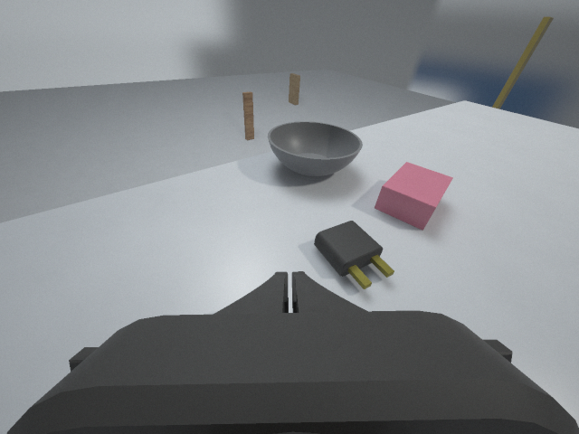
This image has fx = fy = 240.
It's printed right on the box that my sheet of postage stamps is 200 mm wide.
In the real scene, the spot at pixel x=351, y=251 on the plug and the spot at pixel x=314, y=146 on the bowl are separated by 197 mm, point to point.
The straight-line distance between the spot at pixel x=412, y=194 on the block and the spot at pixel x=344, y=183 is 80 mm.
